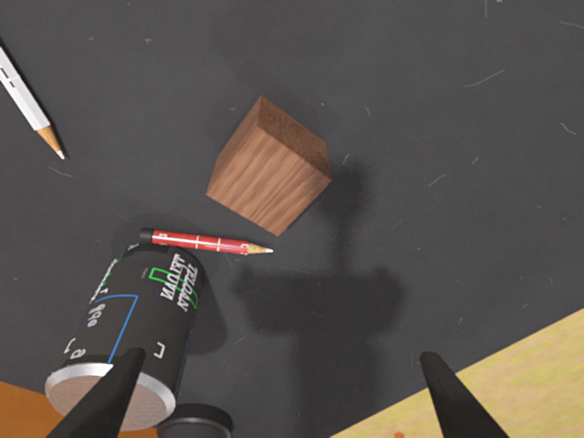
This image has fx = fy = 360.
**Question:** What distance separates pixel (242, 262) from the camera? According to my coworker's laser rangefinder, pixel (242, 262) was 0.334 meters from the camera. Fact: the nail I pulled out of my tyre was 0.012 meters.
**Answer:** 0.334 meters

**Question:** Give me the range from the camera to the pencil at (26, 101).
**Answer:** 0.233 meters

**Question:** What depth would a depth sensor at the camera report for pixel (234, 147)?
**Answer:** 0.223 meters

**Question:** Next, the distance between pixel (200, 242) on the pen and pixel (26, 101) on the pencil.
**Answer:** 0.153 meters

